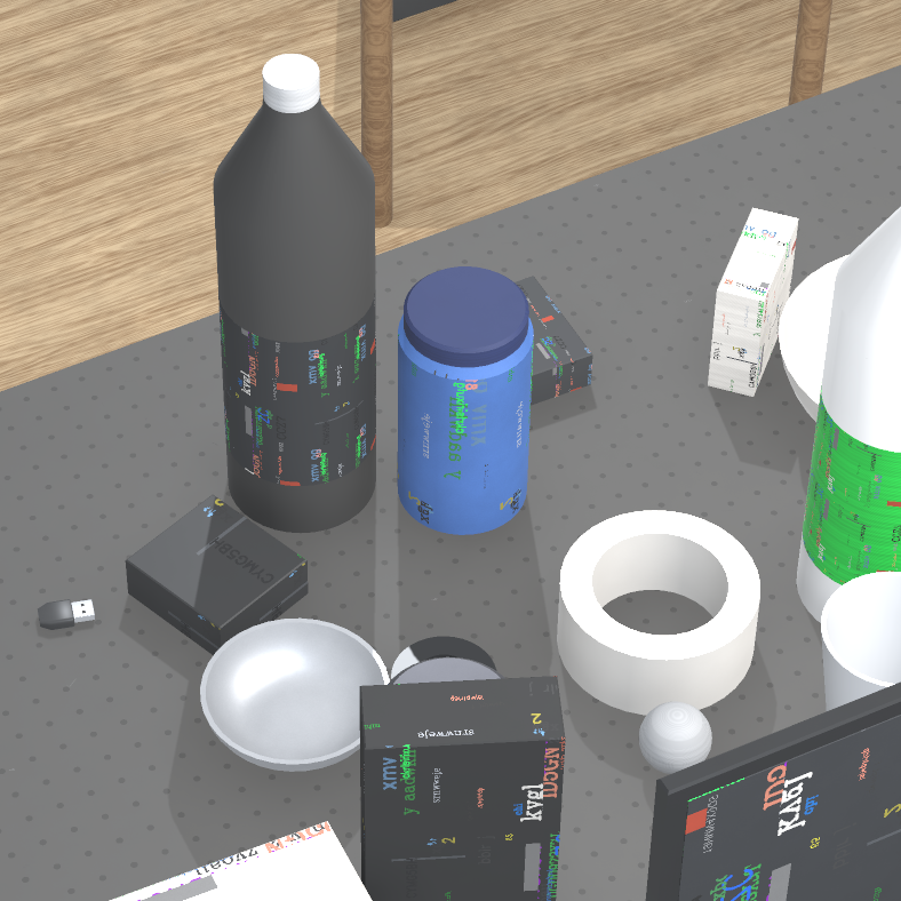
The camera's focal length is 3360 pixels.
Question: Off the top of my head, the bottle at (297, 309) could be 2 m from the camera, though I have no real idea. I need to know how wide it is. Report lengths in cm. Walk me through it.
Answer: Distance from the camera ≈ 185.4 cm
Edge pixels: (218, 294), (375, 292)
Size in pixels = √((375 − 218)² + (294 − 292)²) = 157 px
True size = distance from the camera × size in pixels / focal length = 185.4 × 157 / 3360 = 8.7 cm
